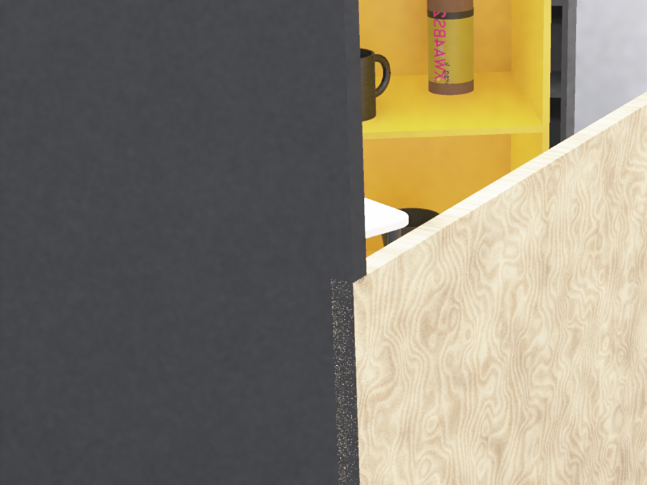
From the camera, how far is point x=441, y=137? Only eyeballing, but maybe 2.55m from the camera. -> approximately 2.03m
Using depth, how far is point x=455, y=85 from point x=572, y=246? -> approximately 0.46m
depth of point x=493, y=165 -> approximately 2.04m
